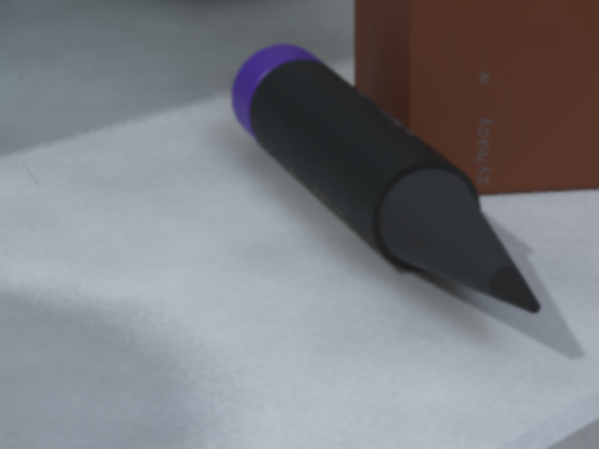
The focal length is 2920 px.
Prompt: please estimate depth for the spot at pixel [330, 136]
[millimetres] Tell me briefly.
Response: It's about 400 mm away.

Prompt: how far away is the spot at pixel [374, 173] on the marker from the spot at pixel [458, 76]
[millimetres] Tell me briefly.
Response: Just about 31 mm.

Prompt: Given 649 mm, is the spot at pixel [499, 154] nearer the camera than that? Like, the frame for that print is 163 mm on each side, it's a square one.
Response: Yep.

